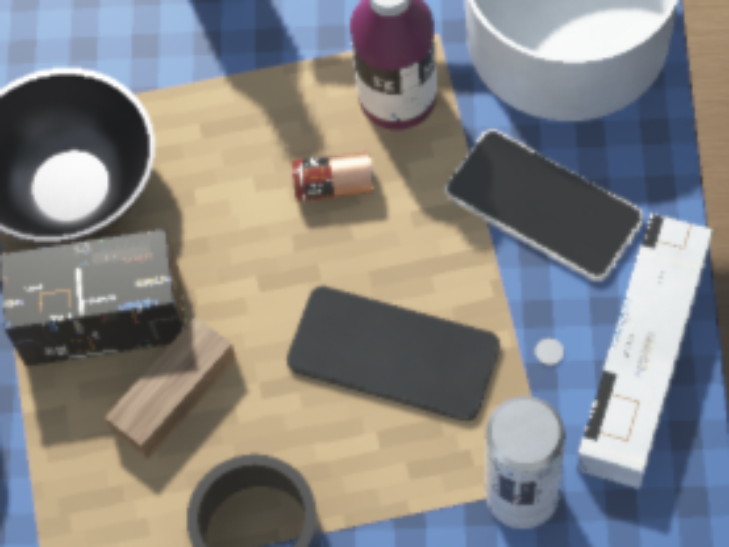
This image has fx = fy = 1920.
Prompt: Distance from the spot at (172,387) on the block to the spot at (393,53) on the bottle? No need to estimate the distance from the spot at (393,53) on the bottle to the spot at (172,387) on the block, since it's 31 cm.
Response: 31 cm.

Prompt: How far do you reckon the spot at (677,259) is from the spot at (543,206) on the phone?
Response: Around 12 cm.

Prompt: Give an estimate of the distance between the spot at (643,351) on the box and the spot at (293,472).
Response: Around 28 cm.

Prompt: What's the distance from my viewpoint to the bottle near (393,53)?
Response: Around 149 cm.

